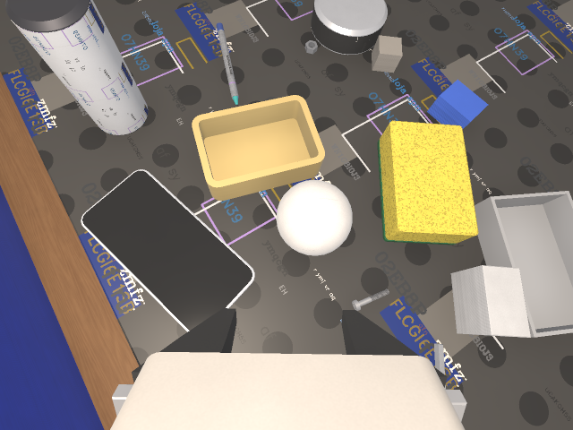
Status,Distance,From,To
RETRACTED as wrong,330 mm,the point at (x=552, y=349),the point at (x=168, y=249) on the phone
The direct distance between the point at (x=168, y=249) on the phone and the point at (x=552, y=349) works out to 364 mm.
